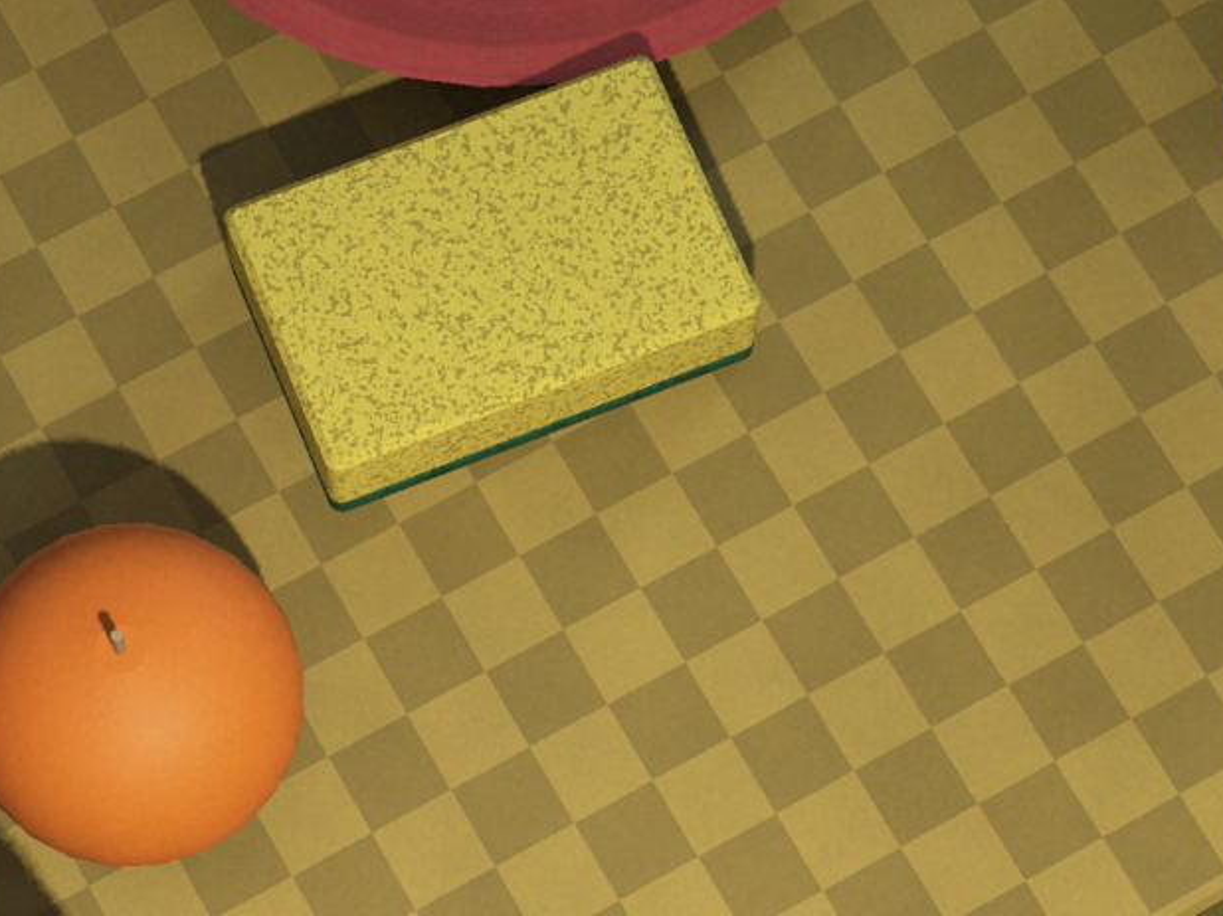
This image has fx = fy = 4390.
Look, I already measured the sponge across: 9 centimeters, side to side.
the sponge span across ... 9 centimeters
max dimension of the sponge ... 13 centimeters
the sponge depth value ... 121 centimeters
